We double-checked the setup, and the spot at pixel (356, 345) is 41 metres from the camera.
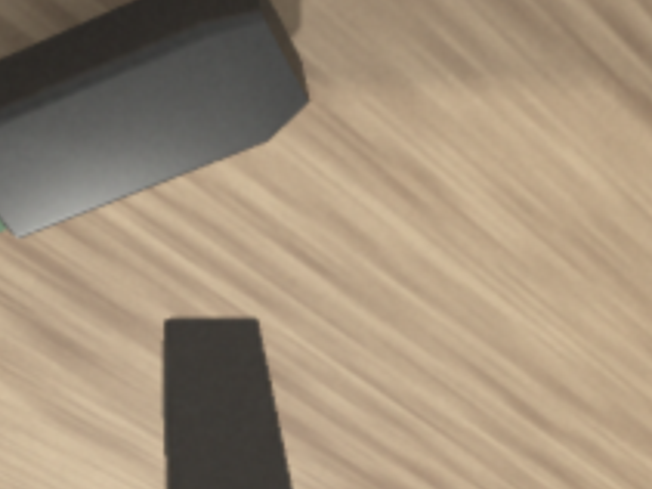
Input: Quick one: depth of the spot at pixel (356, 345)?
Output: I think there's been a mix-up: it looks like 0.19 metres, not 41 metres.
